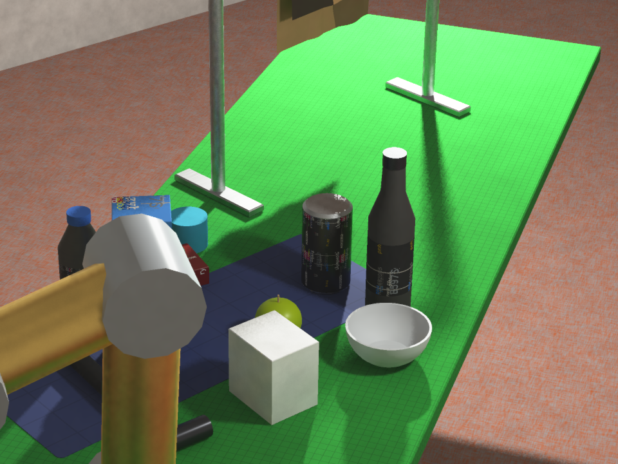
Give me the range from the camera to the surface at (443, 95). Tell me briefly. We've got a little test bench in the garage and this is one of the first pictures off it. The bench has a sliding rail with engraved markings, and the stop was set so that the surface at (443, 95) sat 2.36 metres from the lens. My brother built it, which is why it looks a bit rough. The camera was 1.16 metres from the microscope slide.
2.36 metres.
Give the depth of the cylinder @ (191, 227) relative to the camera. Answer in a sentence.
The depth is 1.96 metres.
